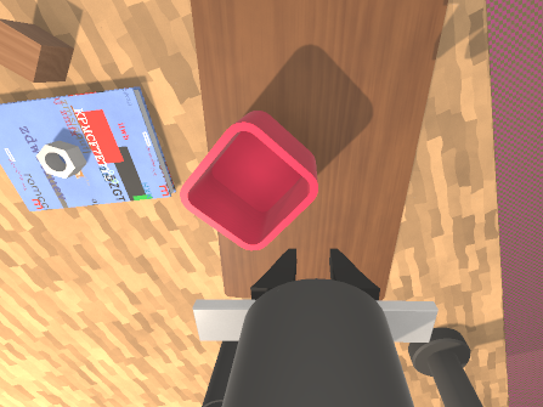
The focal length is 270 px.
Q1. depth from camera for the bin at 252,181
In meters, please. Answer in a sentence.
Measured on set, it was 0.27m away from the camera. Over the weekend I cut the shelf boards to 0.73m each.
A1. The bin at 252,181 sits 0.27m from the camera.

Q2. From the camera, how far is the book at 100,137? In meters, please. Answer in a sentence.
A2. The book at 100,137 sits 0.262m from the camera.

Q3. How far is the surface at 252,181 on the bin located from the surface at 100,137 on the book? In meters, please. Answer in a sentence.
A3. From the surface at 252,181 on the bin to the surface at 100,137 on the book it is 0.138m.

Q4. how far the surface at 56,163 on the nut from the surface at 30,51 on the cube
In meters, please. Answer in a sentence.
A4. The surface at 56,163 on the nut and the surface at 30,51 on the cube are 0.093m apart.

